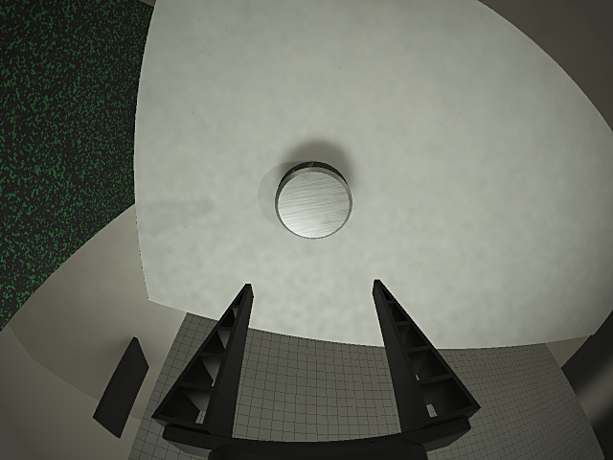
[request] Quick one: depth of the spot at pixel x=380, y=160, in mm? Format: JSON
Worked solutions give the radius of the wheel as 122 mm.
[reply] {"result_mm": 285}
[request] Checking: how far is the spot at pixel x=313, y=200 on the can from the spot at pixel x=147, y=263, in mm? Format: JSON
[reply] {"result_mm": 293}
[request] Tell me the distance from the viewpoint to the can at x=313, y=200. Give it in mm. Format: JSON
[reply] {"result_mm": 273}
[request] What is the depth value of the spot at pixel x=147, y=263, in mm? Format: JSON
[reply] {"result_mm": 362}
